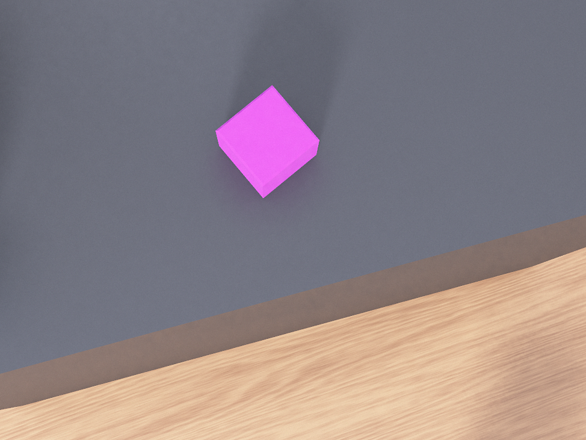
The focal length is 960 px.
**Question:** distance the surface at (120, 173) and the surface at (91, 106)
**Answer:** 24 mm

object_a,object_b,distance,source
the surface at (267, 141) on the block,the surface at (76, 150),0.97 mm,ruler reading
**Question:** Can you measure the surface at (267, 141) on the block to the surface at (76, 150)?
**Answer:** About 65 mm, going by the photo. Is 0.97 mm a typo?

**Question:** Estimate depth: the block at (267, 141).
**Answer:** 286 mm

